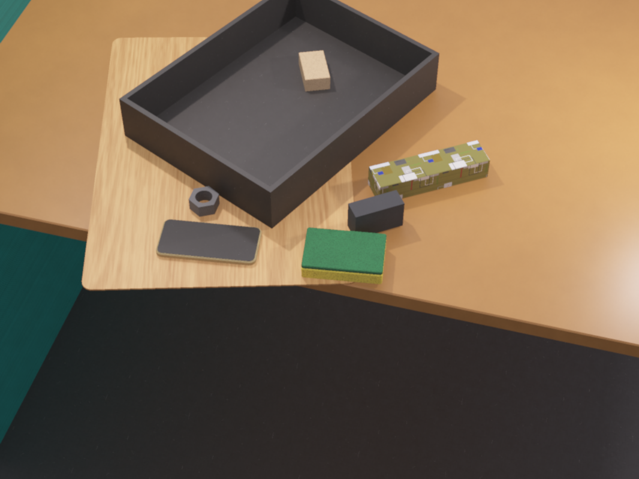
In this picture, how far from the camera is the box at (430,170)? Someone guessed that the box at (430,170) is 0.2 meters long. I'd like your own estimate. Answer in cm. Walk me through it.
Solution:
True size ≈ 18.3 cm
Edges: (370, 186), (487, 157)
Size in pixels = √((487 − 370)² + (186 − 157)²) = 121 px
Focal length ≈ 1210 px
Distance = focal length × true size ÷ size in pixels = 1210 × 18.3 ÷ 121 = 183.0 cm
